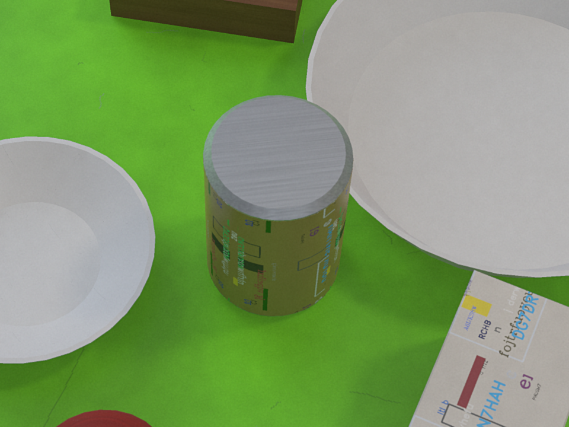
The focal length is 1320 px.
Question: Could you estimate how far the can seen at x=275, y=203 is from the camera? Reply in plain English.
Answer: Roughly 629 millimeters from the viewpoint.

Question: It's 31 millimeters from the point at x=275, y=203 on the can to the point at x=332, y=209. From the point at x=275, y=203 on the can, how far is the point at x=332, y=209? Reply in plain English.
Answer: 31 millimeters

